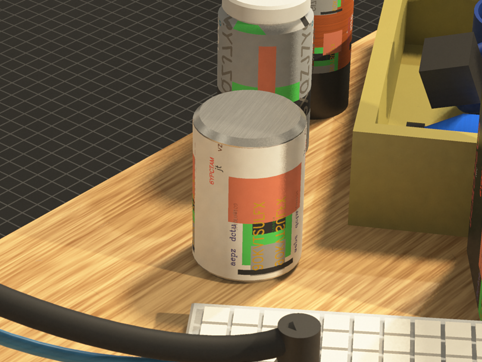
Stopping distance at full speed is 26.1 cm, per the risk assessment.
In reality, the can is 7.3 cm wide.
